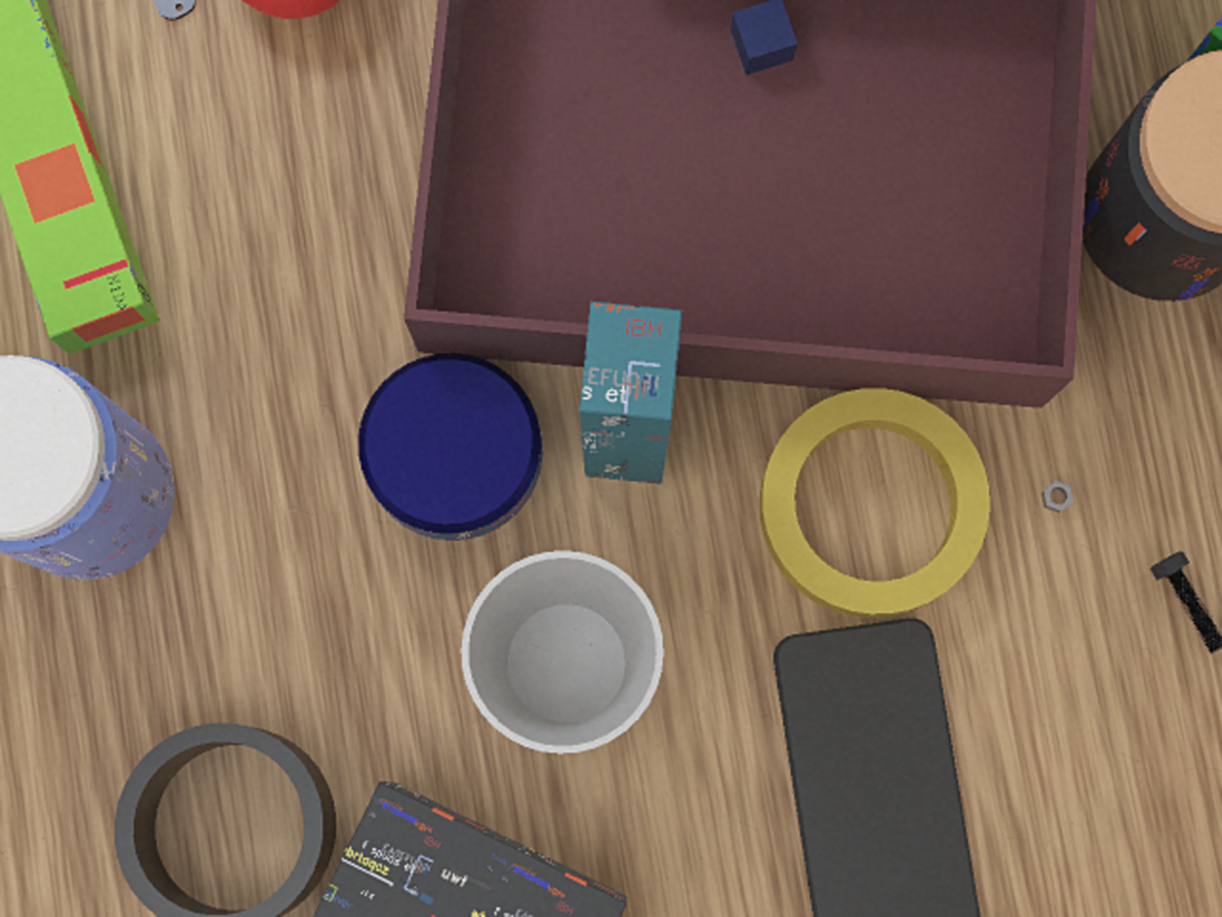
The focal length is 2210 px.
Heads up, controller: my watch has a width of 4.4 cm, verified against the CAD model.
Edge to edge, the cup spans 8.6 cm.
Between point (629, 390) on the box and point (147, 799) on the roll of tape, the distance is 30.9 cm.
